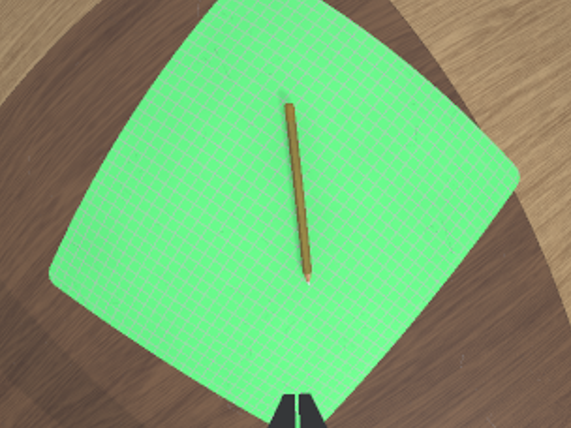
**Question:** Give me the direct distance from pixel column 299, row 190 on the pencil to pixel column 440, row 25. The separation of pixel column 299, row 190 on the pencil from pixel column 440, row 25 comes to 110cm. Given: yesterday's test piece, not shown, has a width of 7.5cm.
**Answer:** 110cm

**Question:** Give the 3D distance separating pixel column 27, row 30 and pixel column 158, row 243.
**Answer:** 127.5cm

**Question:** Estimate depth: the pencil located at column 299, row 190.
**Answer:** 35.4cm

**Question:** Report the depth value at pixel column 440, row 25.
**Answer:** 113.4cm

